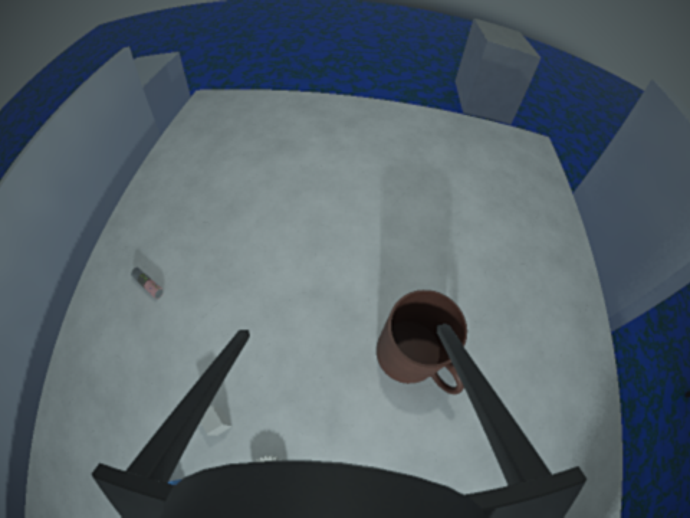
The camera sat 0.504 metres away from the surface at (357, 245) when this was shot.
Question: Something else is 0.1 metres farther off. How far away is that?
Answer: 0.604 metres

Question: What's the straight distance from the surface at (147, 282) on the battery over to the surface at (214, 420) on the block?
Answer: About 0.232 metres

